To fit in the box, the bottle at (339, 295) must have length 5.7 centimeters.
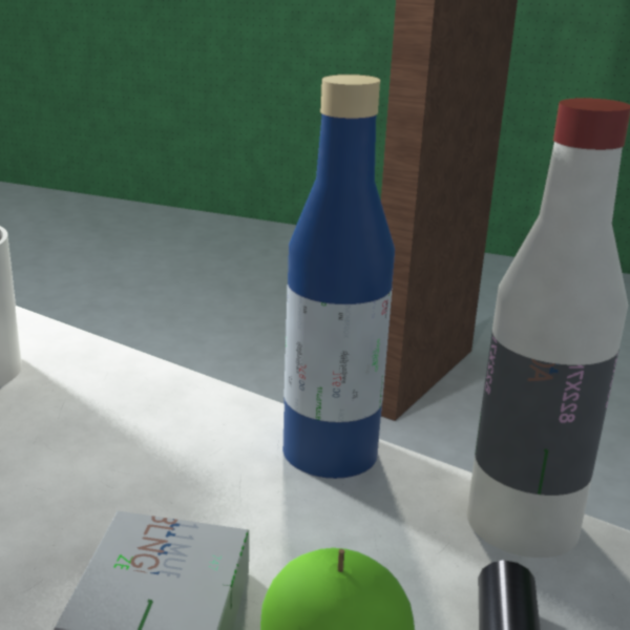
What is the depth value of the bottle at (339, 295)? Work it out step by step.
True size ~ 23.5 cm
Edge pixels: (330, 478), (350, 74)
Apparent size = sqrt((350 - 330)**2 + (478 - 74)**2) = 404 px
Focal length ~ 860 px
Distance = focal length * true size / apparent size = 860 * 23.5 / 404 = 50.0 cm
